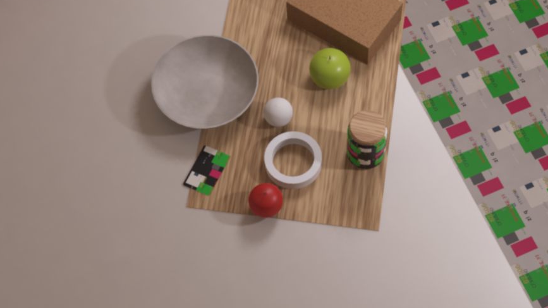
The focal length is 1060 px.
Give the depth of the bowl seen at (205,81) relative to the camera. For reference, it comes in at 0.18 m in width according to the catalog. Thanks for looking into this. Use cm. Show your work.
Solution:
True size: about 18.0 cm (given)
Endpoints: (151, 81), (258, 81)
Size in pixels = 258 - 151 = 107 px
Distance = focal length * true size / size in pixels = 1060 * 18.0 / 107 = 178.3 cm
